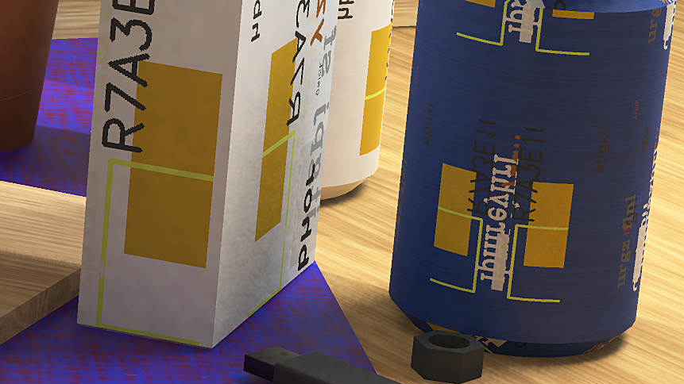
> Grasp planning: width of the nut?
18 mm.
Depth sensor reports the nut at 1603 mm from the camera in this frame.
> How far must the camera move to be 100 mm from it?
1503 mm.
